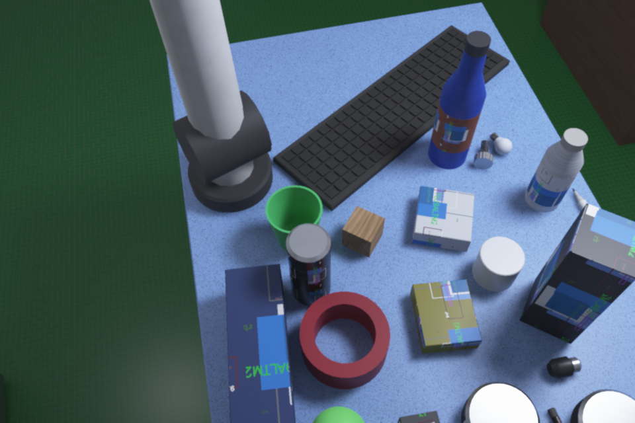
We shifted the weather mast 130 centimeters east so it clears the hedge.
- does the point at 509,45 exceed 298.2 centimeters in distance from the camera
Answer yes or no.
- No.
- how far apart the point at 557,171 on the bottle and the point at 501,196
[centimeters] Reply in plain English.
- A straight line from the point at 557,171 on the bottle to the point at 501,196 would be 11 centimeters long.
